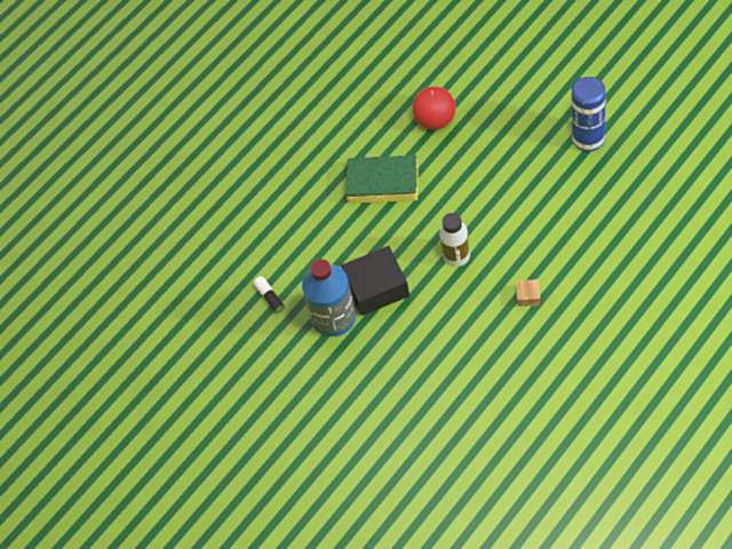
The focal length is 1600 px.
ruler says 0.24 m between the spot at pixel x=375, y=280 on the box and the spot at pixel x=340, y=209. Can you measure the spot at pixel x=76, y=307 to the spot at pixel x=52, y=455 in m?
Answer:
Approx. 0.34 m
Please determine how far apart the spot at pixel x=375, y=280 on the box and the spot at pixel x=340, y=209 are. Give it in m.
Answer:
0.24 m
